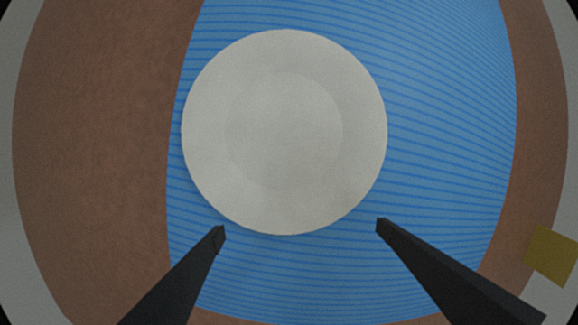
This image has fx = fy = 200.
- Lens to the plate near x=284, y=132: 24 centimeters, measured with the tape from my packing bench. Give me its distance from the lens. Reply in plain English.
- Depth: 24 centimeters.
